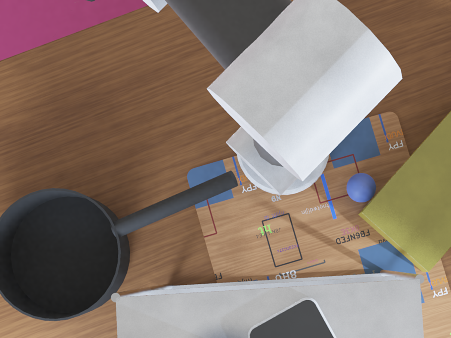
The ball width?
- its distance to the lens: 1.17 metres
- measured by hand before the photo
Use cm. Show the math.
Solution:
Depth = 117.0 cm (your figure)
Opposite edges: (346, 187), (375, 187)
Span in the image = 375 - 346 = 29 px
Focal length ≈ 1080 px
Actual span = depth · span in the image / focal length = 117.0 · 29 / 1080 = 3.1 cm
